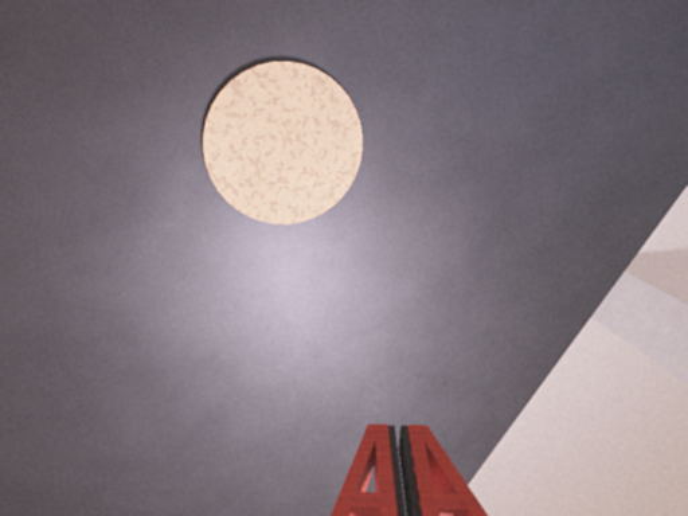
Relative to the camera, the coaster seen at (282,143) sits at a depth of 25 cm.
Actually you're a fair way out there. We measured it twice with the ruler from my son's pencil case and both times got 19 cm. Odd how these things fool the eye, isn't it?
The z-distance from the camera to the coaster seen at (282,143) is 19 cm.
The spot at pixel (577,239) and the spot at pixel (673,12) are 13 cm apart.
